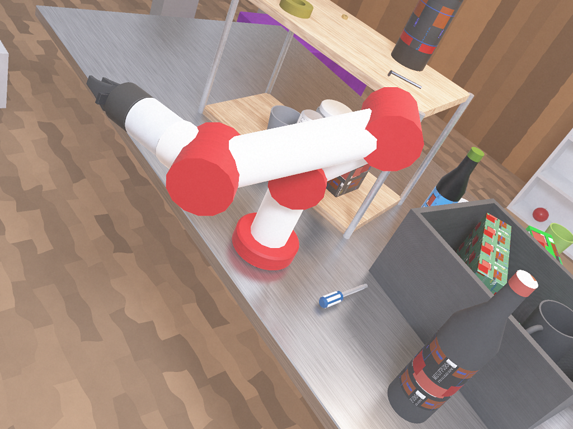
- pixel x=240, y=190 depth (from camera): 108.7 cm.
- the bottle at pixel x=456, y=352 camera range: 71.4 cm.
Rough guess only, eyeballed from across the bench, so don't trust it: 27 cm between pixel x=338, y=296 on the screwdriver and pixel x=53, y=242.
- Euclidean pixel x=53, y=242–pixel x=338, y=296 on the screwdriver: 102.3 cm.
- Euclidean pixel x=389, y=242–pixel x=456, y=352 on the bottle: 31.4 cm.
